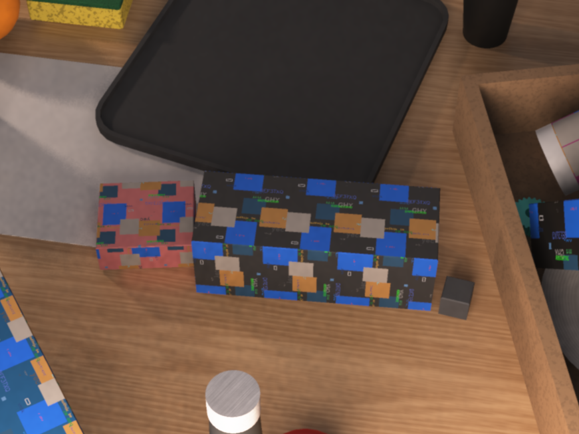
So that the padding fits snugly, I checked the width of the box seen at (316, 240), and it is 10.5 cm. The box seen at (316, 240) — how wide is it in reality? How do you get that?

Actual span = 10.5 cm (from the question)
There's nothing to calculate: the width is 10.5 cm.
